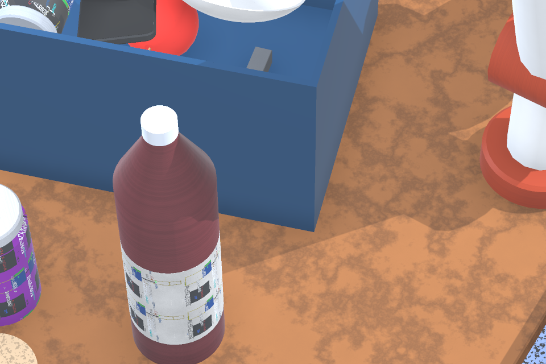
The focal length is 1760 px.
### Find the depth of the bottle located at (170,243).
1.49 meters.

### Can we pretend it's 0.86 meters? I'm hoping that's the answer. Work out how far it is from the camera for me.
1.49 meters.

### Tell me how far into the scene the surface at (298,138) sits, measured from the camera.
1.63 meters.

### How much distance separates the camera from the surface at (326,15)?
1.91 meters.

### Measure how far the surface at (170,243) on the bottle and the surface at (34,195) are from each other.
0.32 meters.

